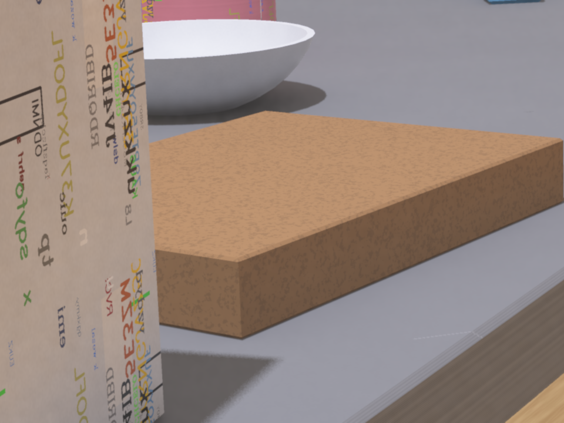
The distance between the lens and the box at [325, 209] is 50 cm.
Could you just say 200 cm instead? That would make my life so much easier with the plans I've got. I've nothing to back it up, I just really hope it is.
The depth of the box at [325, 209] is 50 cm.
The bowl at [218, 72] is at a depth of 73 cm.
